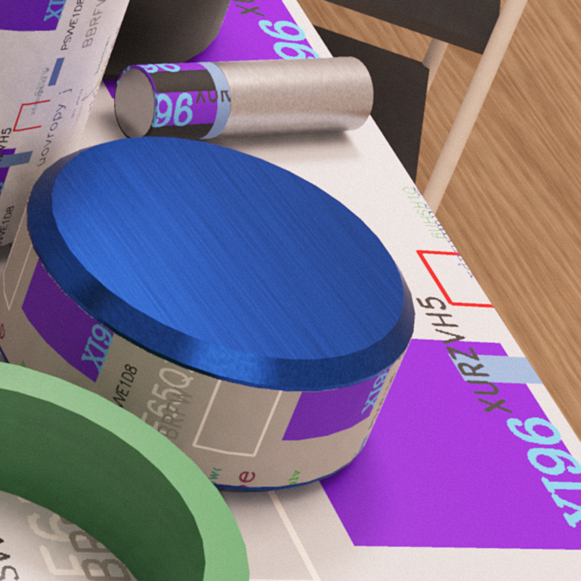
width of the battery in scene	1.8 centimeters
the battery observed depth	74.4 centimeters
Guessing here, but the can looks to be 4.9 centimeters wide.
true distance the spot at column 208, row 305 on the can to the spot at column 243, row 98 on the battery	12.7 centimeters
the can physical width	8.5 centimeters
